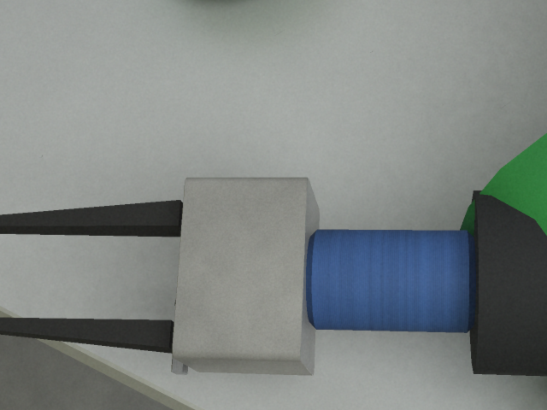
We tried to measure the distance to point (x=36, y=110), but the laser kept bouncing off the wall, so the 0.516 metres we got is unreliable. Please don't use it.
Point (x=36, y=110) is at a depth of 0.641 metres.
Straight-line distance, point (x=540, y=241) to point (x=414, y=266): 0.056 metres.
